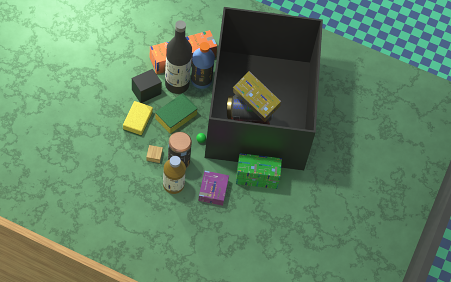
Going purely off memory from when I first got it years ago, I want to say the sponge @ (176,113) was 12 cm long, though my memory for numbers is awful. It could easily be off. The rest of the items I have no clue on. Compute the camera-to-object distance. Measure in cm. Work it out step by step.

True size ≈ 11.7 cm
Edge pixels: (160, 124), (191, 102)
Size in the image = sqrt((191 - 160)^2 + (124 - 102)^2) = 38 px
Focal length ≈ 960 px
Depth = focal length * true size / size in the image = 960 * 11.7 / 38 = 295.6 cm
